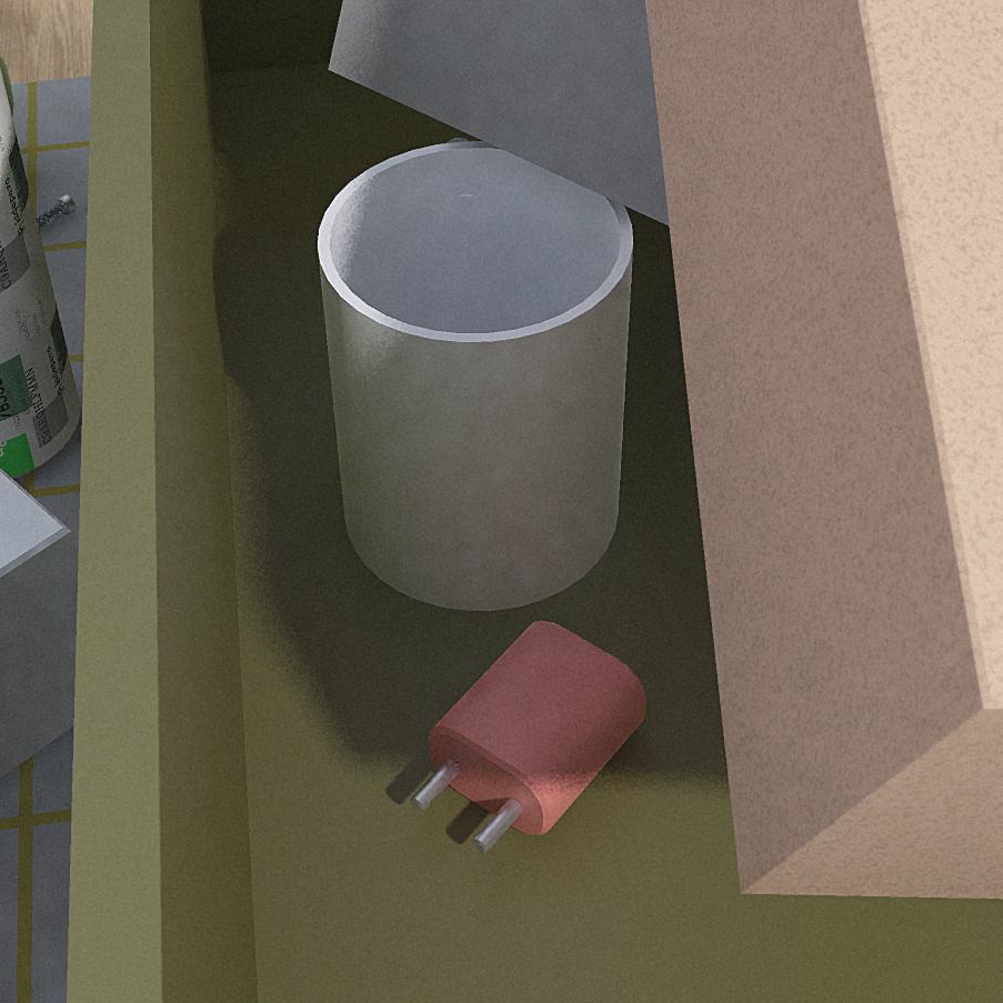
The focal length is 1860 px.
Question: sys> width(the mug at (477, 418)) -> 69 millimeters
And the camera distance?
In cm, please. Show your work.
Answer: Real size ≈ 6.9 cm (given)
Endpoints: (330, 374), (625, 374)
Size in the image = 625 - 330 = 295 px
Distance from the camera = focal length × real size / size in the image = 1860 × 6.9 / 295 = 43.5 cm
